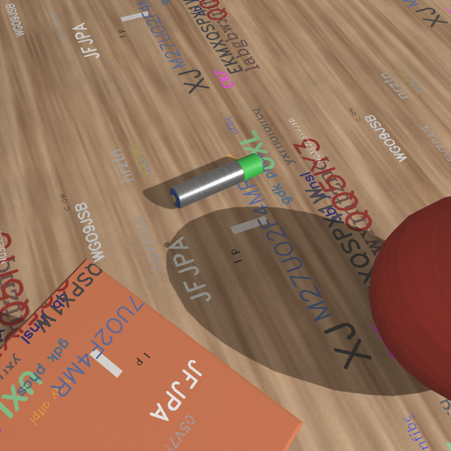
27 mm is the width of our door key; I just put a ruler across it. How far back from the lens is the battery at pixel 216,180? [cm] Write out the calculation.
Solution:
Physical size ≈ 1.0 cm
Opposite edges: (212, 170), (220, 190)
Size in pixels = √((220 - 212)² + (190 - 170)²) = 22 px
Focal length ≈ 480 px
Distance = focal length × physical size / size in pixels = 480 × 1.0 / 22 = 21.8 cm
